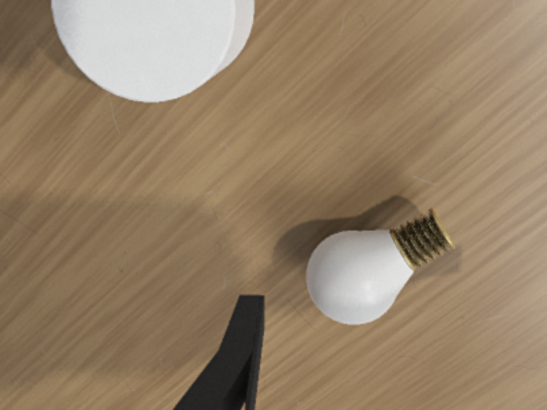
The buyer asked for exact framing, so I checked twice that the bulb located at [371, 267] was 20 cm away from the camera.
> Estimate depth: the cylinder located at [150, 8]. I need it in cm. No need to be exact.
That's 16 cm.
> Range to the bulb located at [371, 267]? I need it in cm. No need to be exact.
20 cm, as you mentioned.
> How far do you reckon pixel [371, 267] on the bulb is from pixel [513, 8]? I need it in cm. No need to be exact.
It comes to 11 cm.
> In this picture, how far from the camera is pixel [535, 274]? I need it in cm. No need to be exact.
The camera is 23 cm from pixel [535, 274].
